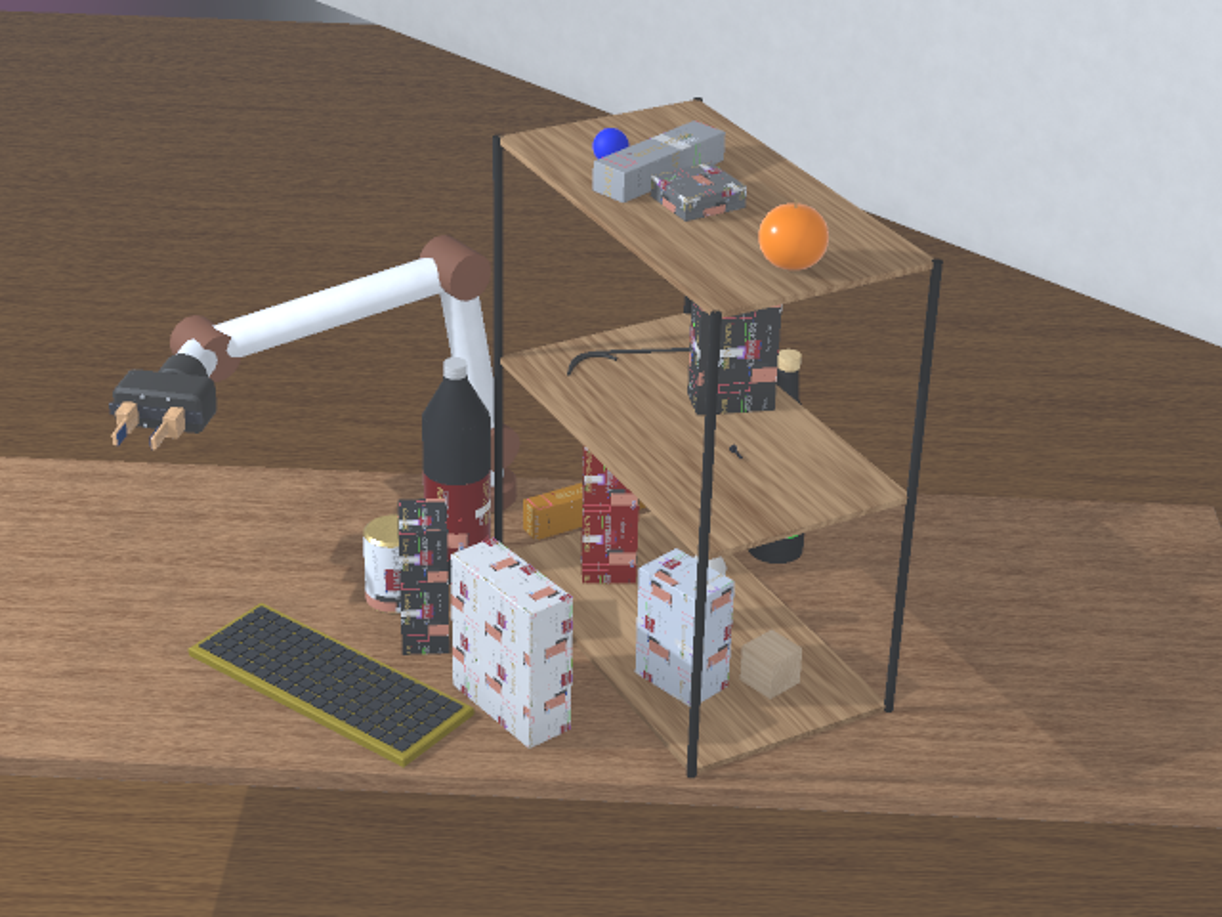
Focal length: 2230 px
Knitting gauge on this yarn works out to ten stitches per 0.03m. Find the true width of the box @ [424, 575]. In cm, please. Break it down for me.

Distance from the camera: about 276.4 cm
Edge pixels: (400, 576), (447, 576)
Span in pixels = 447 - 400 = 47 px
Real span = distance from the camera * span in pixels / focal length = 276.4 * 47 / 2230 = 5.8 cm
